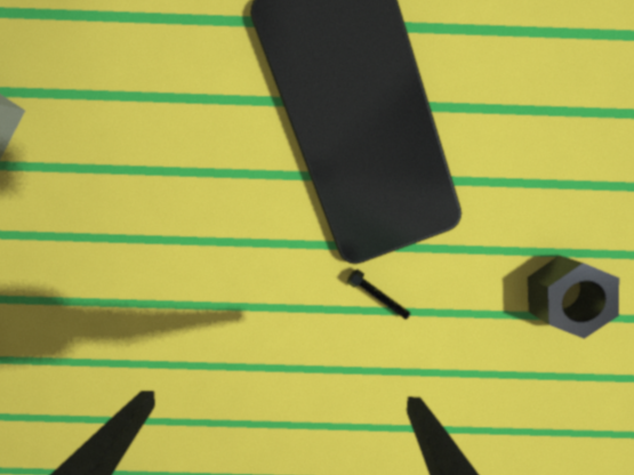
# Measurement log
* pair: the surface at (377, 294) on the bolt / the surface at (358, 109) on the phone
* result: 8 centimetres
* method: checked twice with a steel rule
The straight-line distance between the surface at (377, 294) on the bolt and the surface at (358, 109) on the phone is 8 centimetres.
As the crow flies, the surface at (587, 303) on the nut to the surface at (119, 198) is 21 centimetres.
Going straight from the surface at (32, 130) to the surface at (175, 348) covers 11 centimetres.
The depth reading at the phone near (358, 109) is 15 centimetres.
